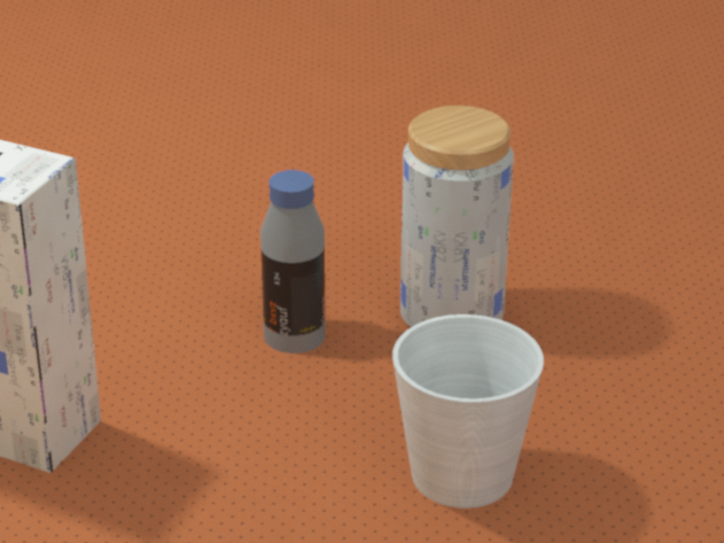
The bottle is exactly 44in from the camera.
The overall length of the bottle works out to 5in.
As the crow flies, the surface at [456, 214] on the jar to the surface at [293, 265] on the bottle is 4.4in.
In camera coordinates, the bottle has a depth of 44in.
